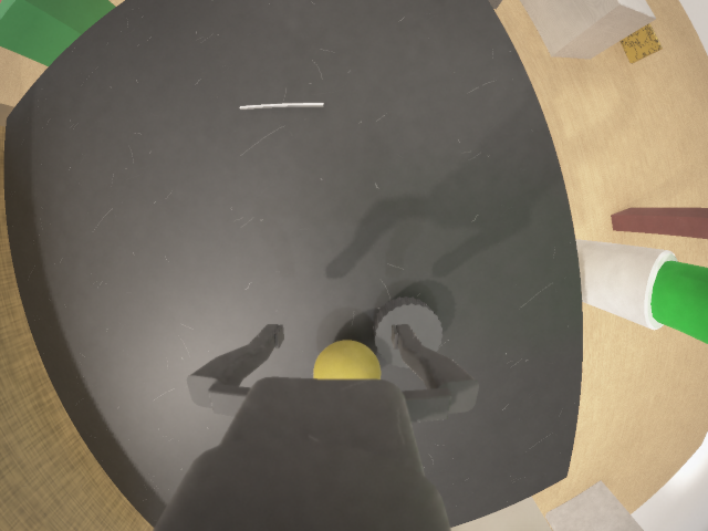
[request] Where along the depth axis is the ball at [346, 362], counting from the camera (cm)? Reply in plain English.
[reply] Estimated at 17.5 cm.
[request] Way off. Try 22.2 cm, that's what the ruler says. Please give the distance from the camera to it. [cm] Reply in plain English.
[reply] Depth: 22.2 cm.
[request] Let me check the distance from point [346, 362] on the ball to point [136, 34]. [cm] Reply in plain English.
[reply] 46.4 cm
